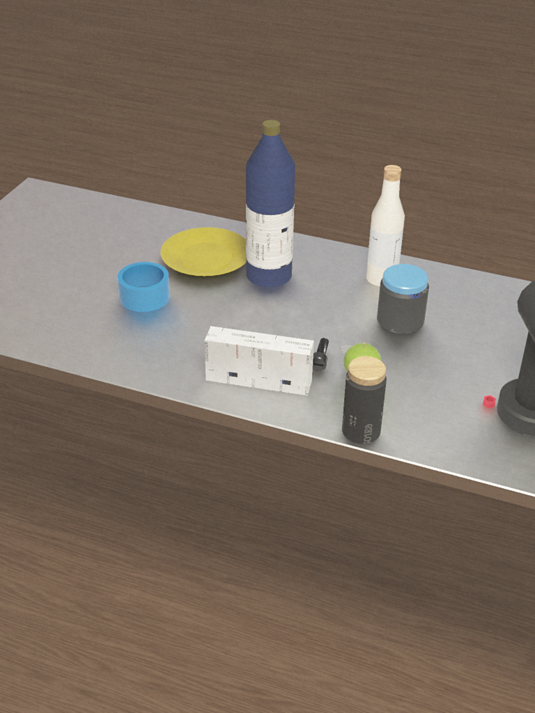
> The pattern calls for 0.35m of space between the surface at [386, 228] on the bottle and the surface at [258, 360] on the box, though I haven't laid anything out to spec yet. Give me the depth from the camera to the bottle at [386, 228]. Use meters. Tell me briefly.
I'd say 1.8m.
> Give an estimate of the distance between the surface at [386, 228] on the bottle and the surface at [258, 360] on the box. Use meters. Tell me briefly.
My estimate is 0.39m.
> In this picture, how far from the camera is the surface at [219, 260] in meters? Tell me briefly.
I'd estimate 1.94m.
